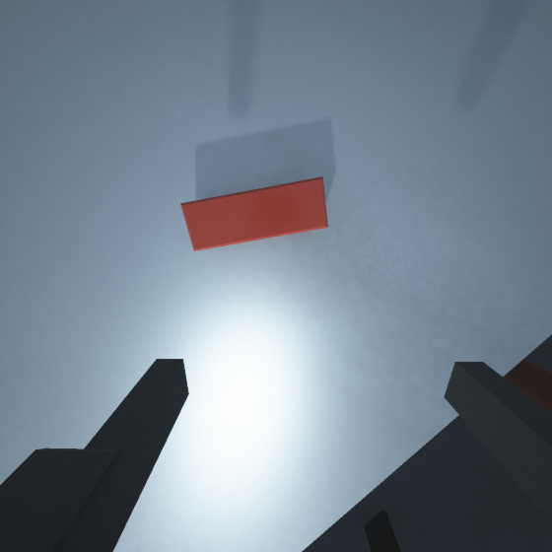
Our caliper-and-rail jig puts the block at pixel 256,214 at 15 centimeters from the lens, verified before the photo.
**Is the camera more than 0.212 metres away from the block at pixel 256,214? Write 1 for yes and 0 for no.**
0

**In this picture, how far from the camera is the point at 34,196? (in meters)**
0.177 metres

